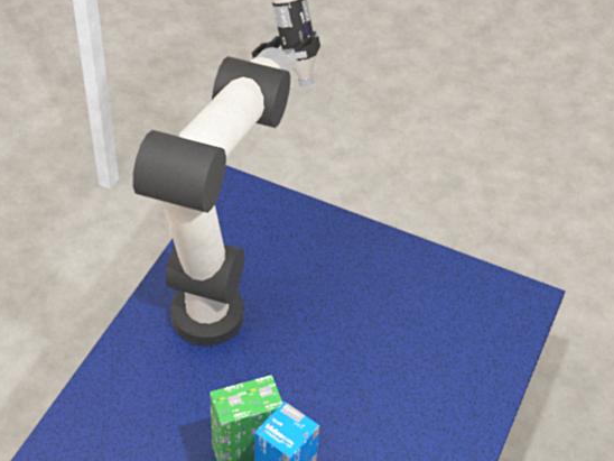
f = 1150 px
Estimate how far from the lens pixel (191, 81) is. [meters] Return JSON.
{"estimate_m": 3.4}

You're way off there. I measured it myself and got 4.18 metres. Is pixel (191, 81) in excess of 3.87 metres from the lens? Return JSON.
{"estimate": true}

